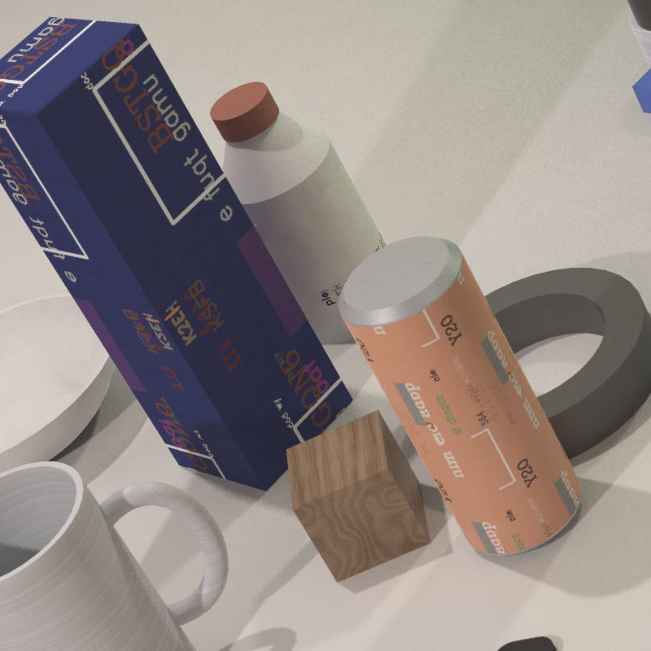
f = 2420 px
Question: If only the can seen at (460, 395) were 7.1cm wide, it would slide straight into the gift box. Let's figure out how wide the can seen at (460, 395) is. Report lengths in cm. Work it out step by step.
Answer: Distance ≈ 96.1 cm
Edges: (404, 426), (520, 366)
Apparent size = √((520 - 404)² + (426 - 366)²) = 131 px
True size = distance · apparent size / focal length = 96.1 · 131 / 2420 = 5.2 cm
